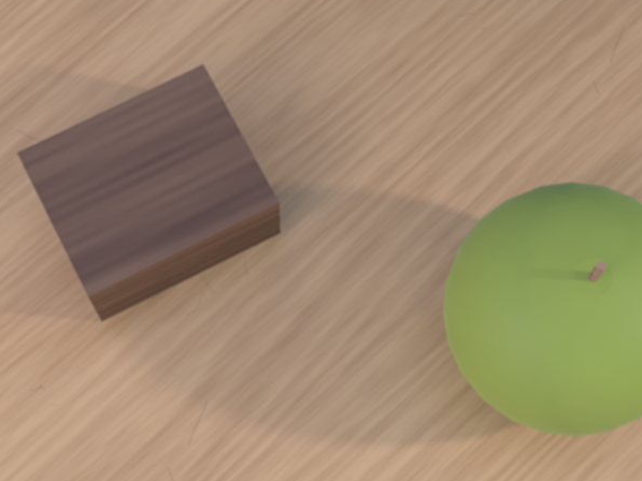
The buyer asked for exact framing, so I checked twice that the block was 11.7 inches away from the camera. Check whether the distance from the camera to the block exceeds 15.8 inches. No.
